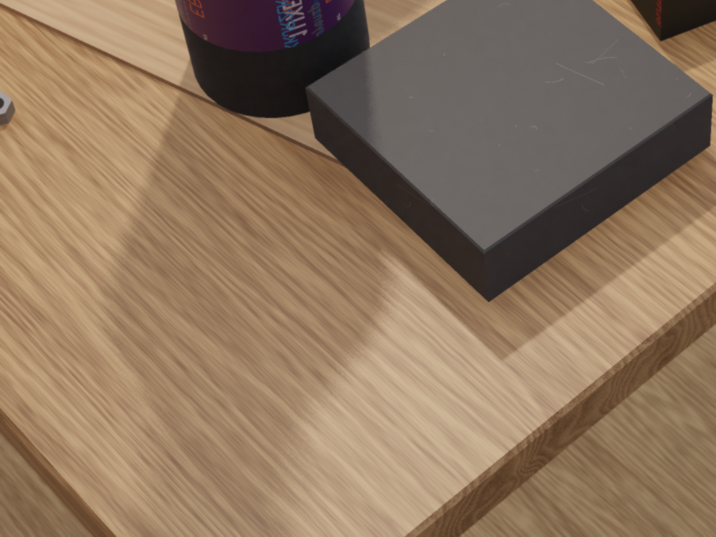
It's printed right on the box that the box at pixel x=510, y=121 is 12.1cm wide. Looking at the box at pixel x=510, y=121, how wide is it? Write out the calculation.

Real size = 12.1 cm, as given
There's nothing to calculate: the width is 12.1 cm.
